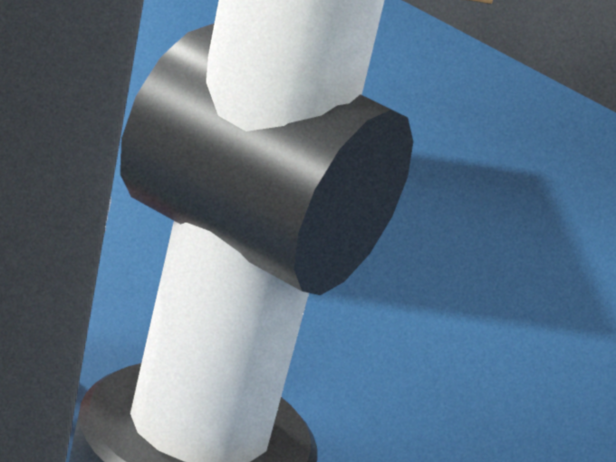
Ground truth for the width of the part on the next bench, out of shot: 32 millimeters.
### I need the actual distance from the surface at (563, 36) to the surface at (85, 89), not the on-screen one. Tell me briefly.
Around 1064 millimeters.

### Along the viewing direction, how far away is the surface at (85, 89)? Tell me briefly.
355 millimeters, roughly.

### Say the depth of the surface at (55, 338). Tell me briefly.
Roughly 385 millimeters.

